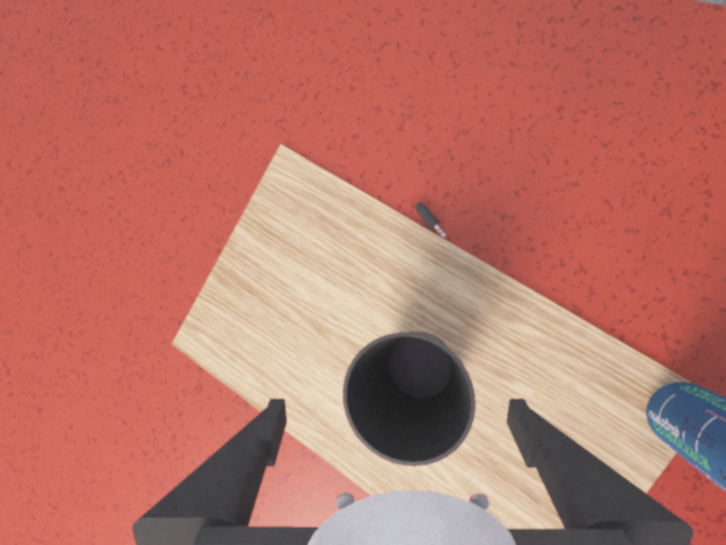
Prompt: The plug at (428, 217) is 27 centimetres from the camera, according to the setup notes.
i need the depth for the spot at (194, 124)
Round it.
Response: 32 centimetres

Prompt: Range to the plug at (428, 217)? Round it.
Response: 27 centimetres

